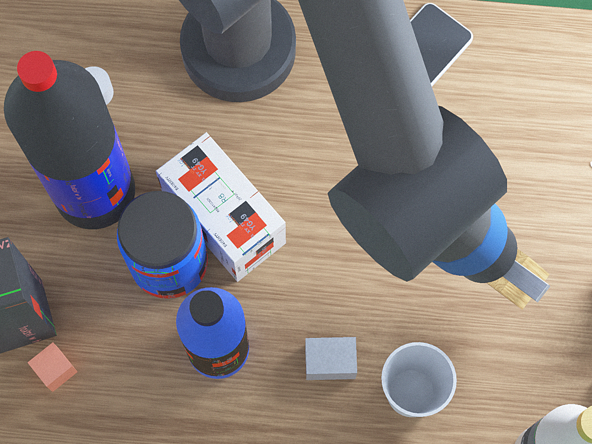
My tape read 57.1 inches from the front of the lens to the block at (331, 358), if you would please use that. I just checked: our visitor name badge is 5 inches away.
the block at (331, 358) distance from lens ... 57.1 inches
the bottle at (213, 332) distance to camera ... 51.6 inches
